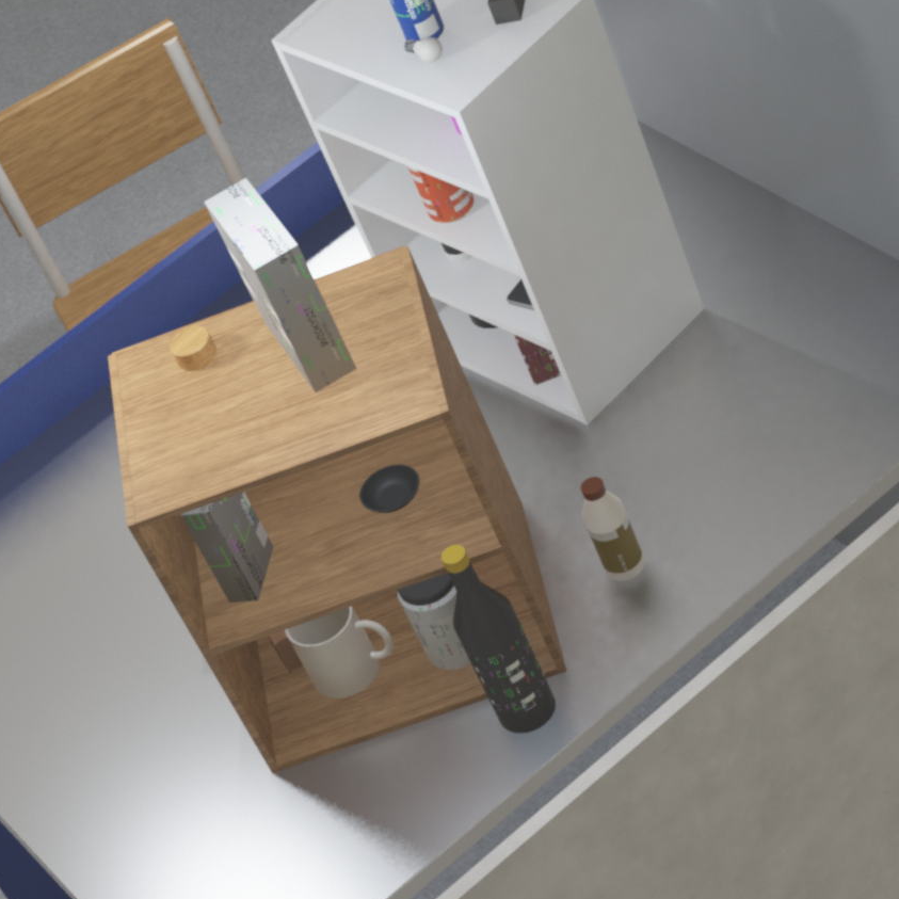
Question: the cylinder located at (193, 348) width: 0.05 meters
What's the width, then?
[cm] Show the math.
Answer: True size = 5.0 cm (given)
No estimate is needed, so the answer is 5.0 cm.
